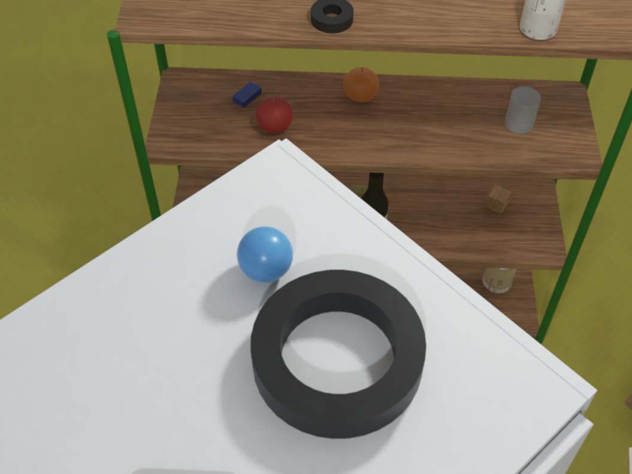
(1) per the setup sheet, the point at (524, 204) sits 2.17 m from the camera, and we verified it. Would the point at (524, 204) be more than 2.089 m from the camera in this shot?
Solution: yes
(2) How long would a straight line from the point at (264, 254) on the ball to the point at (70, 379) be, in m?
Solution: 0.167
